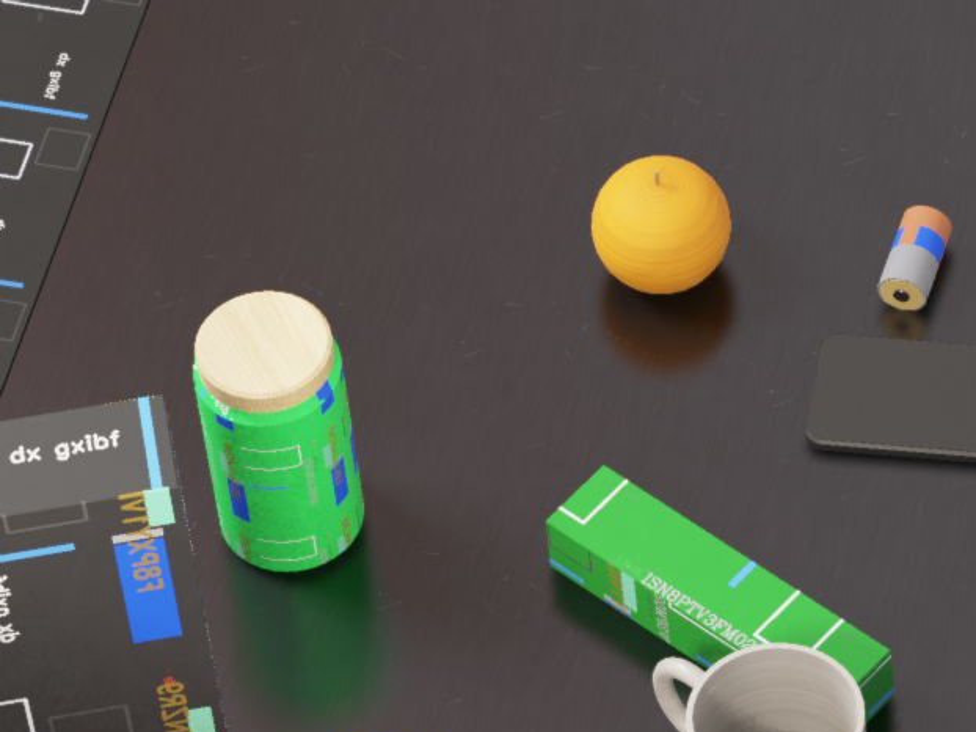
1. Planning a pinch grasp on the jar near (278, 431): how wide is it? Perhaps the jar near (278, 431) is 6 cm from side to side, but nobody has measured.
7 cm
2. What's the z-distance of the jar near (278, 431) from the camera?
340 cm
